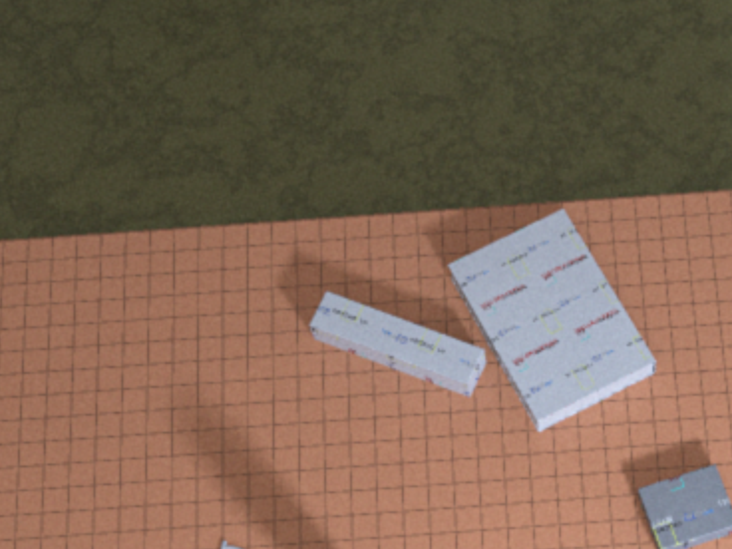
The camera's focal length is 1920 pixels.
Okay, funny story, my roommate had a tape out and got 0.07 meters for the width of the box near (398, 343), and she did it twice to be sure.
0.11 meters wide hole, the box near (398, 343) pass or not yes
